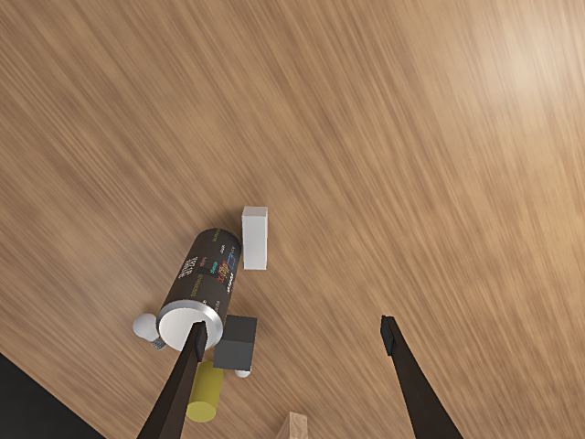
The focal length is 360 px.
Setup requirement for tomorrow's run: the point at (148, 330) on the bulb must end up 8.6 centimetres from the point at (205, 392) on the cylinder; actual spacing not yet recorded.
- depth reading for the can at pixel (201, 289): 29.3 centimetres
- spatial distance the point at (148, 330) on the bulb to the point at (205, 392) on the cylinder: 10.1 centimetres
